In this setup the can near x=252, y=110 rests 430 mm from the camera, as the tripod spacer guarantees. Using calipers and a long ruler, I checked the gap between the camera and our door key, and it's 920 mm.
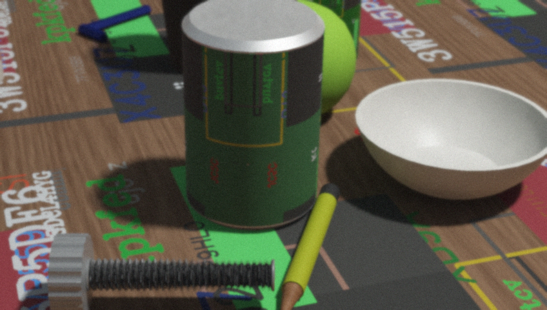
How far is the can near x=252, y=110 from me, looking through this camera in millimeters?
430 mm
